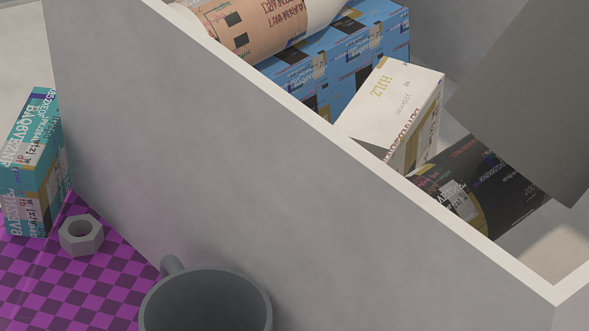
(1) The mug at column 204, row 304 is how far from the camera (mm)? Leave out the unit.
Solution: 719
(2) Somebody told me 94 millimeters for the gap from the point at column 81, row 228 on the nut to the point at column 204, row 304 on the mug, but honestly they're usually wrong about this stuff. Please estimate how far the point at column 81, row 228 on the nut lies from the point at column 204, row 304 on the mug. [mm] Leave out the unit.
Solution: 145
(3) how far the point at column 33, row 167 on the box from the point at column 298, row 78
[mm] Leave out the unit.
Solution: 184
